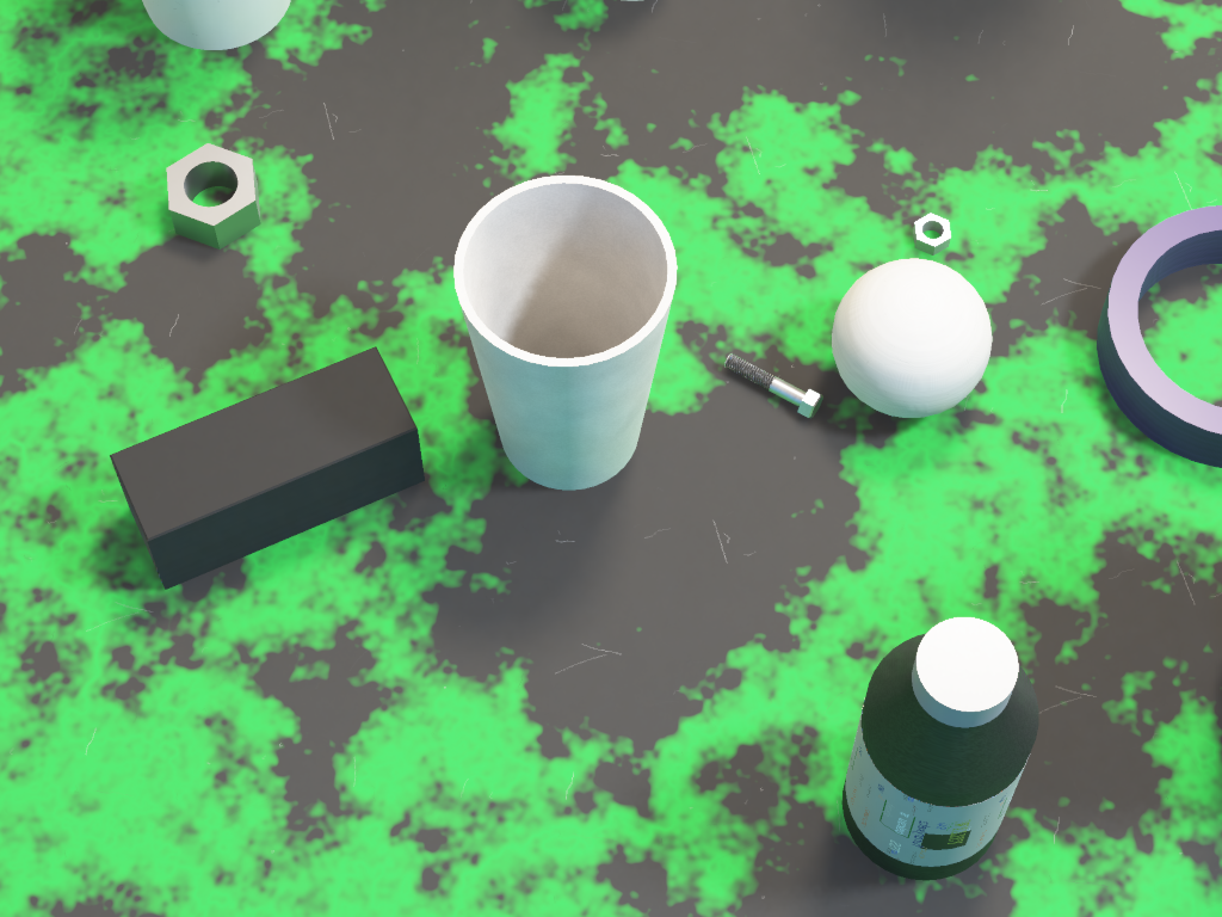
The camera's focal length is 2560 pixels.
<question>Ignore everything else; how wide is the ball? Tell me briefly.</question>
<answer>roughly 0.055 m</answer>
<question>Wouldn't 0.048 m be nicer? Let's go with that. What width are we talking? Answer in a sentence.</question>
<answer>It's about 0.055 m across.</answer>
